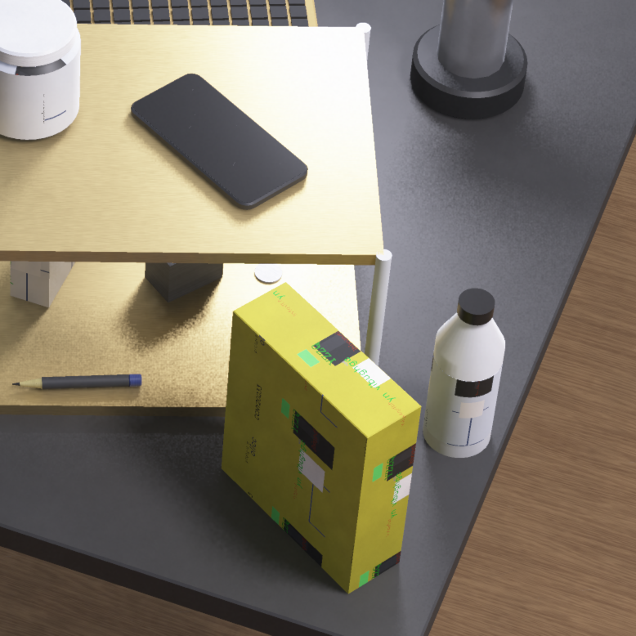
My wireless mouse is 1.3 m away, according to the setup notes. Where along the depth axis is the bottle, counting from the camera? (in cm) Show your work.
Physical span: about 5.7 cm
Opposite edges: (432, 367), (500, 378)
Span in pixels = sqrt((500 - 432)^2 + (378 - 367)^2) = 69 px
Focal length: about 3130 px
Depth = focal length * physical span / span in pixels = 3130 * 5.7 / 69 = 258.6 cm
